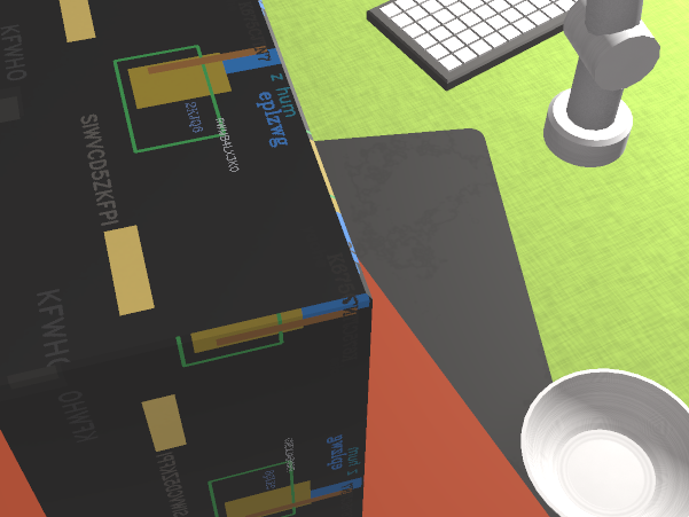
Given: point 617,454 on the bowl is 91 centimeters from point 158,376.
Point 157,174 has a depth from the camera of 22.8 centimeters.
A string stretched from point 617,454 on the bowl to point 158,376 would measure 91 centimeters.
